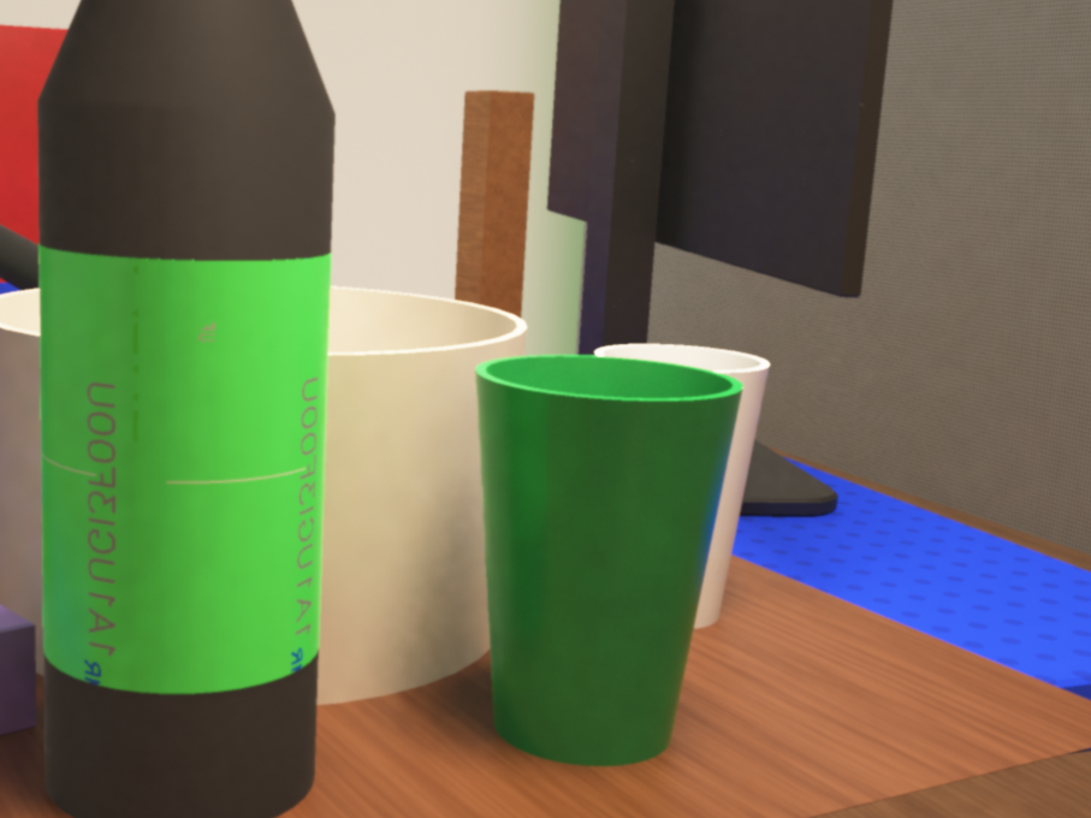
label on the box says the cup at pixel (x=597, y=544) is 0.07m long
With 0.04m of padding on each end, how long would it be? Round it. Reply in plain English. That comes to 0.15m.
